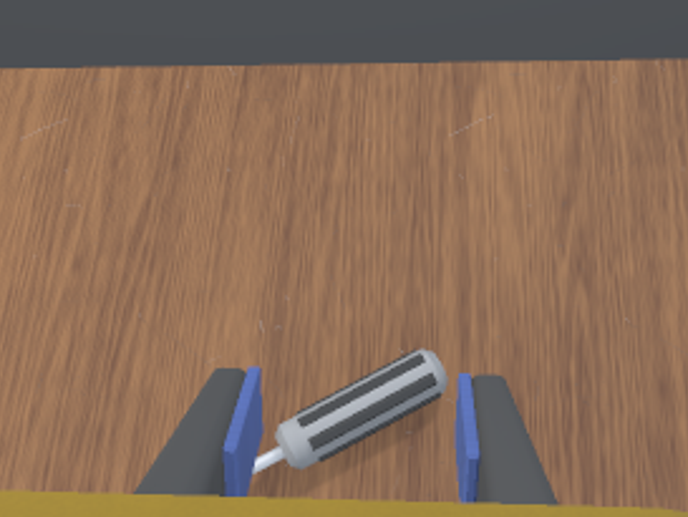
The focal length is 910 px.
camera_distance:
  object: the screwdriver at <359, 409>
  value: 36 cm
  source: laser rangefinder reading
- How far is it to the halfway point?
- 18 cm.
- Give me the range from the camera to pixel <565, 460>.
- 36 cm.
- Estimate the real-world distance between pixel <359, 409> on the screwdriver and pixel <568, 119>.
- 18.1 cm.
